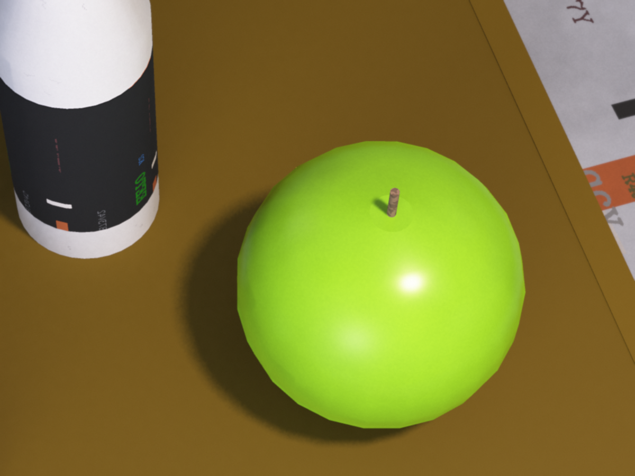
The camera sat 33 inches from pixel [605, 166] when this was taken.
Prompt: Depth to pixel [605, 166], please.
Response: 33 inches

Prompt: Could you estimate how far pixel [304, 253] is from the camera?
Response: 18.4 inches

